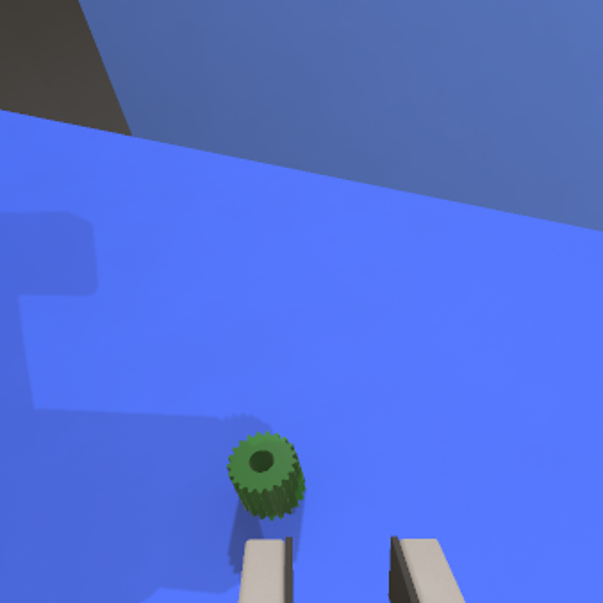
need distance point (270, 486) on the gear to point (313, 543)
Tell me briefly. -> Straight-line distance, point (270, 486) on the gear to point (313, 543): 1.2 in.
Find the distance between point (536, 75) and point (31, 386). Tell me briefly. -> Going straight from point (536, 75) to point (31, 386) covers 21 in.
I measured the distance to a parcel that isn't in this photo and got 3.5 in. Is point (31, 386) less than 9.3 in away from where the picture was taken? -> nope
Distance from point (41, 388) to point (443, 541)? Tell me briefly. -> As the crow flies, point (443, 541) to point (41, 388) is 8.4 in.
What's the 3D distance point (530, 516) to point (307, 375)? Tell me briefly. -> Between point (530, 516) and point (307, 375), the distance is 4.6 in.
